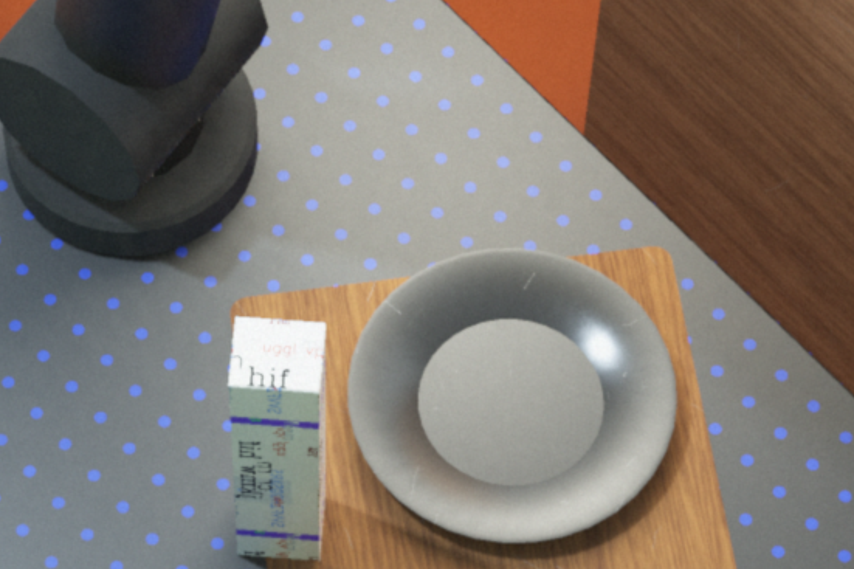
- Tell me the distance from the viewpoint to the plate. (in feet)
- Roughly 6.4 ft.
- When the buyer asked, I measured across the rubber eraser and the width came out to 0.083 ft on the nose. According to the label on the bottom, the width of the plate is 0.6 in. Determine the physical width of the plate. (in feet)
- About 0.6 ft, going by the photo. Is 0.6 in a typo?
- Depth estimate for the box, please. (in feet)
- Depth: 5.9 ft.
